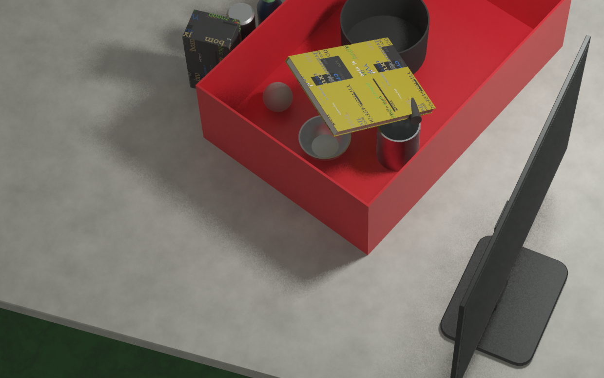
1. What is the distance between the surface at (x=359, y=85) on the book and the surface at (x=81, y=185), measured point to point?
about 0.55 metres
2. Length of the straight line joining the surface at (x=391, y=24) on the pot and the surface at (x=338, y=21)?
about 0.11 metres
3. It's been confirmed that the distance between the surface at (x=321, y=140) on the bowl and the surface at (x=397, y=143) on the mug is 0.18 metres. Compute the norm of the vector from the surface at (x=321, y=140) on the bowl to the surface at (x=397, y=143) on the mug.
0.18 metres
